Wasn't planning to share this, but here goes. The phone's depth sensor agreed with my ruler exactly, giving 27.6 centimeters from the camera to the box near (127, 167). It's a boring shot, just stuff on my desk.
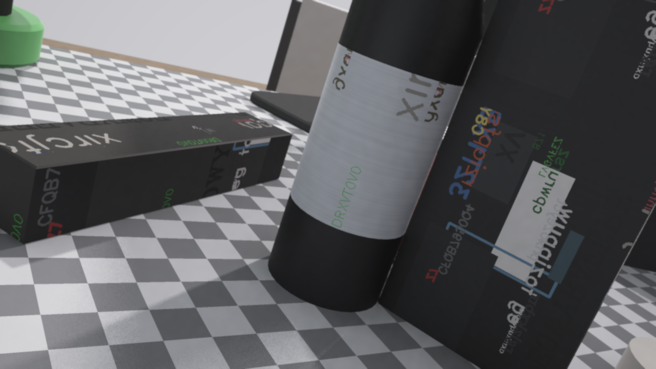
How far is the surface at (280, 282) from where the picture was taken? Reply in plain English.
The range from the camera to the surface at (280, 282) is 27.8 centimeters.

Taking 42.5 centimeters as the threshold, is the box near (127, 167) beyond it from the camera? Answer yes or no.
No.

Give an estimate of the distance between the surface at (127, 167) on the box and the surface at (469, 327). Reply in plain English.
The distance from the surface at (127, 167) on the box to the surface at (469, 327) is 17.7 centimeters.

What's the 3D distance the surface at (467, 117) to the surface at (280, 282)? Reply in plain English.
Between the surface at (467, 117) and the surface at (280, 282), the distance is 11.6 centimeters.

